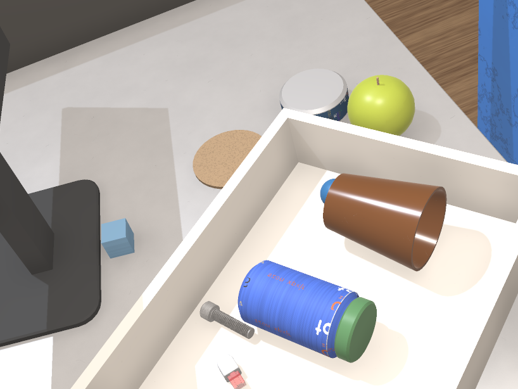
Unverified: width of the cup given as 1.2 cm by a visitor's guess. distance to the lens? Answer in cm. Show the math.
Actual size ≈ 7.2 cm
Edges: (371, 249), (395, 180)
Size in pixels = sqrt((395 - 371)^2 + (249 - 180)^2) = 73 px
Focal length ≈ 740 px
Depth = focal length * actual size / size in pixels = 740 * 7.2 / 73 = 73.0 cm
